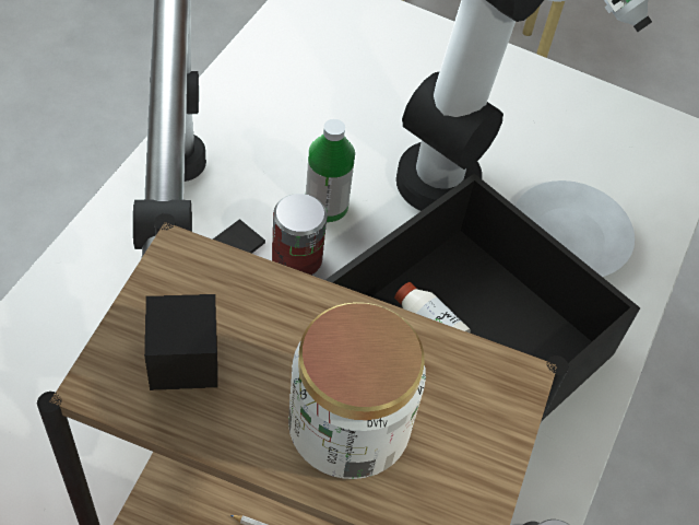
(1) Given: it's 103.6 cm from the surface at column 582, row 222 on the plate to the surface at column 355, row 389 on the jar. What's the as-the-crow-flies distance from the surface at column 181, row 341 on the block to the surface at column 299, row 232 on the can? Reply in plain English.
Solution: Measured in 3D, the distance from the surface at column 181, row 341 on the block to the surface at column 299, row 232 on the can is 71.5 cm.
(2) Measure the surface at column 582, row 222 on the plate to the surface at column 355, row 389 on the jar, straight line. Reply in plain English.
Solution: The segment joining the surface at column 582, row 222 on the plate and the surface at column 355, row 389 on the jar has a length of 103.6 cm.
